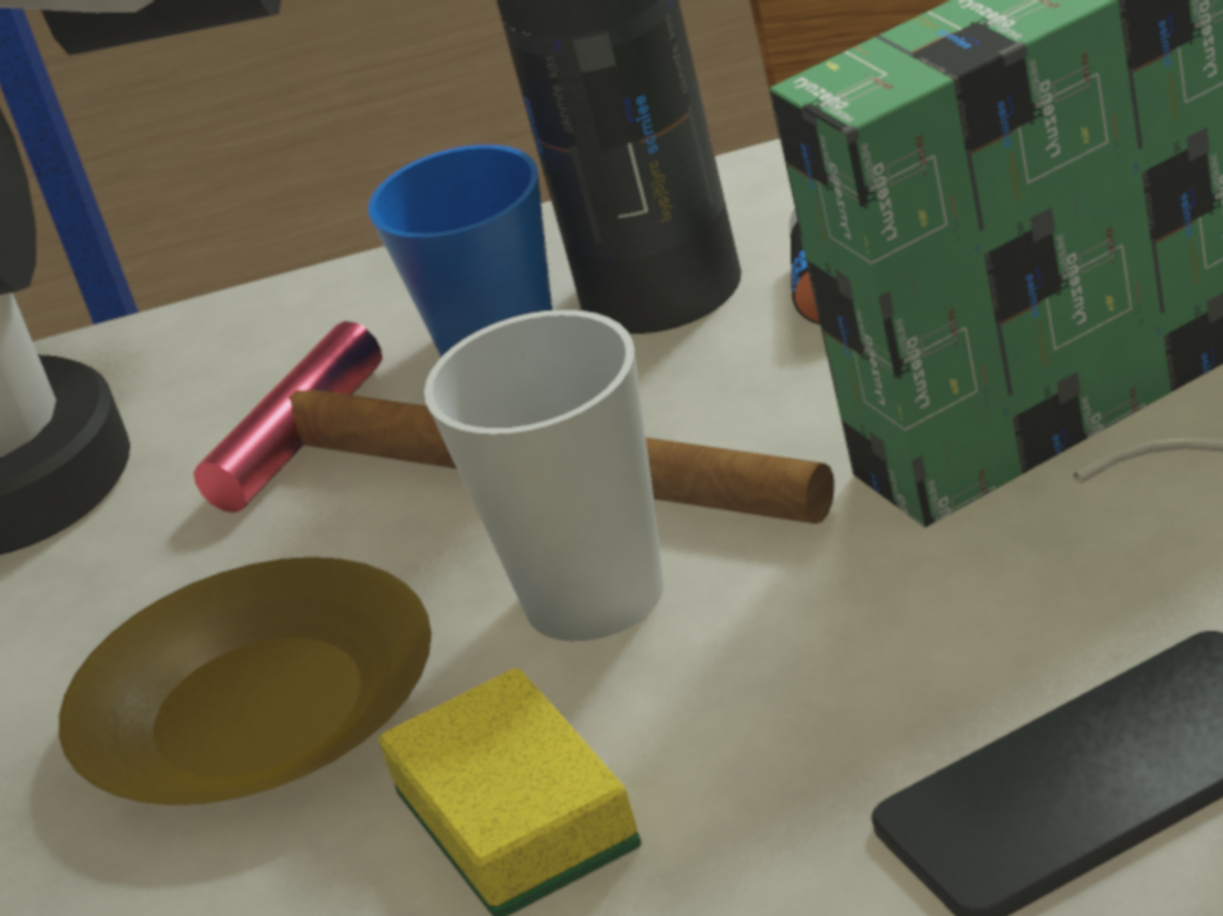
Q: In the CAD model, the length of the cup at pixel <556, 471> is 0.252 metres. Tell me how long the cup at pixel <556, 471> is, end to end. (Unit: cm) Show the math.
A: Actual size ≈ 25.2 cm (as stated)
No estimate is needed, so the answer is 25.2 cm.
